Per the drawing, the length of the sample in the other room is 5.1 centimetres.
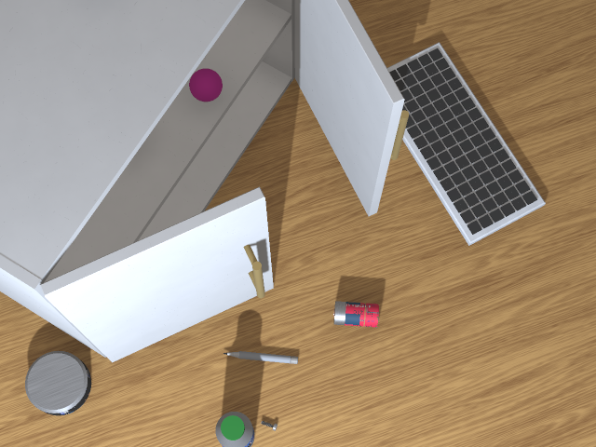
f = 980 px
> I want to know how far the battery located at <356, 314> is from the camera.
135.8 centimetres
